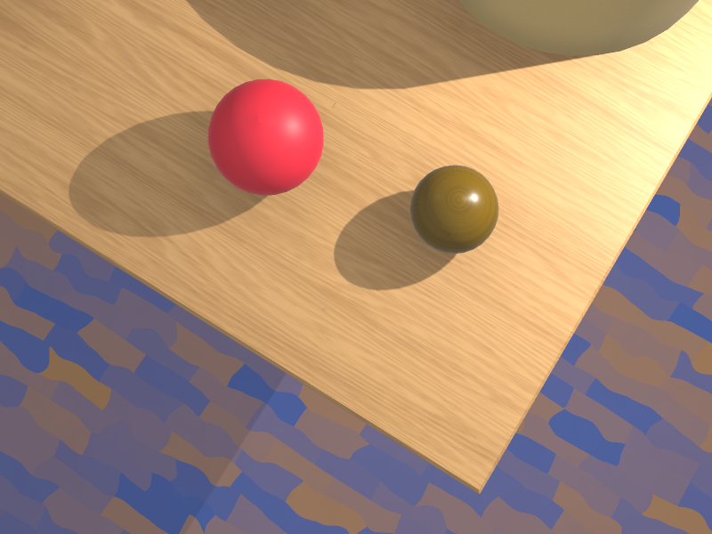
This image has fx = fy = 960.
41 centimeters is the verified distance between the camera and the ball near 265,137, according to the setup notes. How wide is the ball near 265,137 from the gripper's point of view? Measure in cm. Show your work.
Depth ~ 41.0 cm (given)
Endpoints: (214, 162), (317, 111)
Span in the image = sqrt((317 - 214)**2 + (162 - 111)**2) = 115 px
Actual span = depth * span in the image / focal length = 41.0 * 115 / 960 = 4.9 cm
